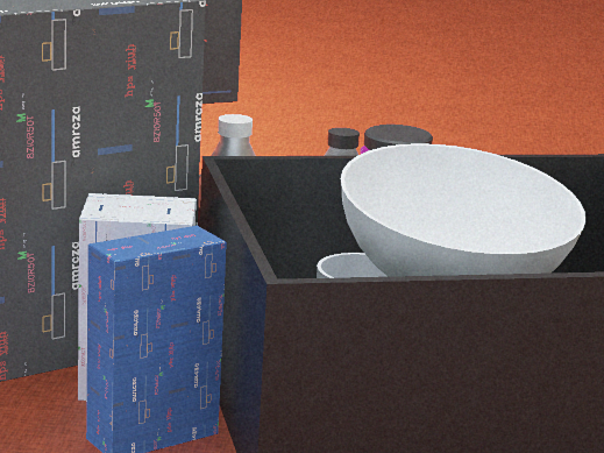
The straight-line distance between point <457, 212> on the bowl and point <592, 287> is 23.7 centimetres.
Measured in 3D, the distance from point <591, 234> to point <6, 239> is 53.5 centimetres.
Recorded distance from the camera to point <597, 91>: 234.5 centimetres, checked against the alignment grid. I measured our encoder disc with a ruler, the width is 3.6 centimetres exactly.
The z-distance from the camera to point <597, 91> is 234.5 centimetres.
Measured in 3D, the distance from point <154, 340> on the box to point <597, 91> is 137.9 centimetres.
